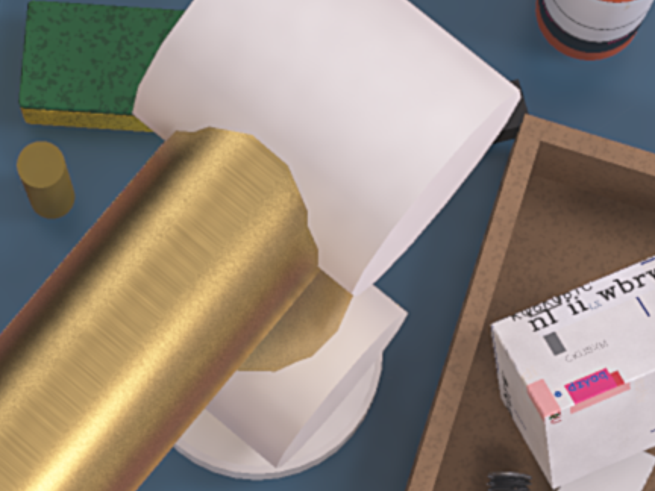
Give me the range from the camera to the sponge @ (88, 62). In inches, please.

53.6 inches

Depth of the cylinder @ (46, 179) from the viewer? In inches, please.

51.5 inches

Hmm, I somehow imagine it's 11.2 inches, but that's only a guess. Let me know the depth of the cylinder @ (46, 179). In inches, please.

51.5 inches

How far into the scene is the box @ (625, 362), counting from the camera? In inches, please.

49 inches

